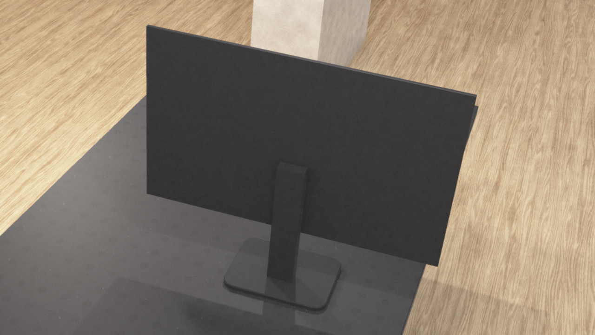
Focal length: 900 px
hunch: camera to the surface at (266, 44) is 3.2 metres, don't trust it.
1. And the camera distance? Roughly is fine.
3.5 metres
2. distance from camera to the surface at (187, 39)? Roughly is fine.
1.7 metres
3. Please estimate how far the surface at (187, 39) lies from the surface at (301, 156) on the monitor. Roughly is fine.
0.3 metres
